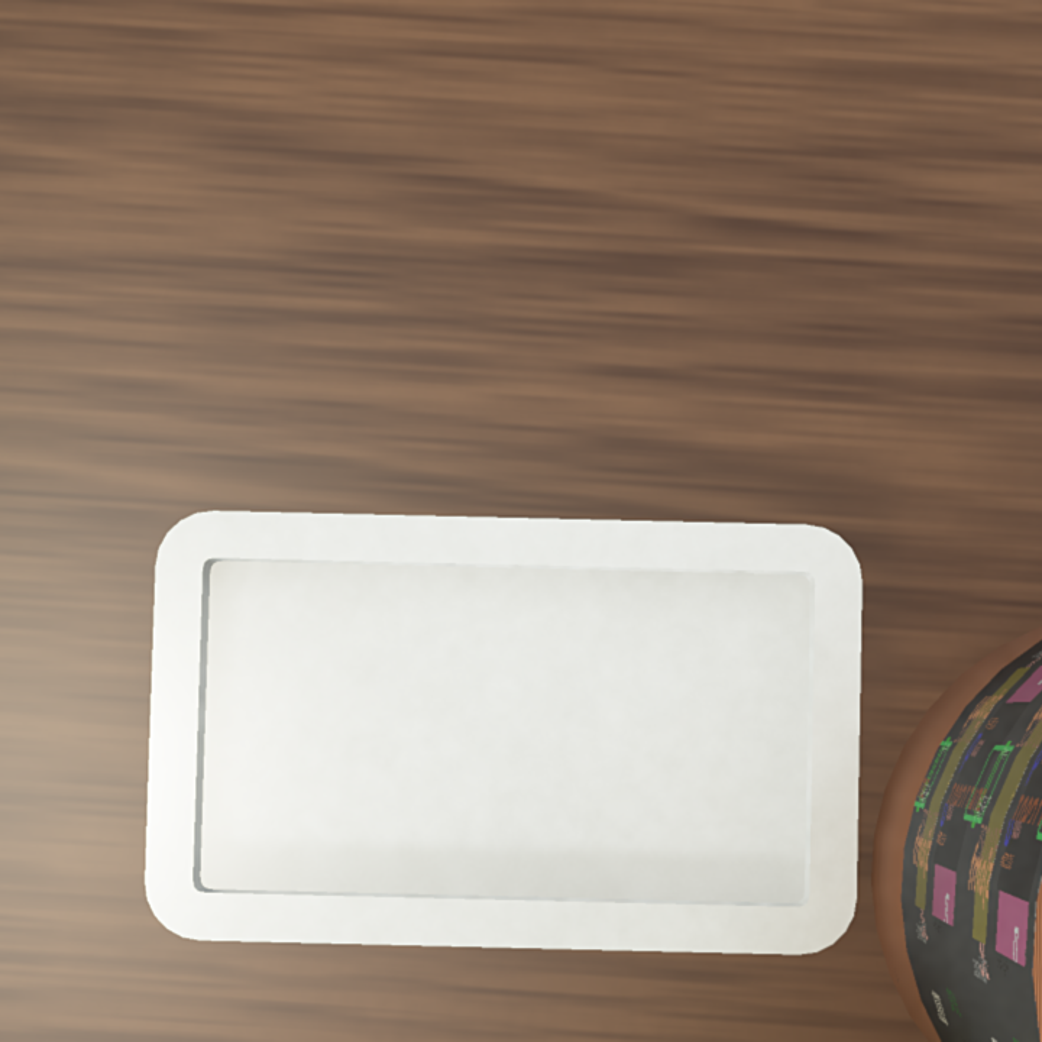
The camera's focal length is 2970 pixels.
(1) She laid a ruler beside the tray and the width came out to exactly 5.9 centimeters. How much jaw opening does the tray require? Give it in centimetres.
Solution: 5.9
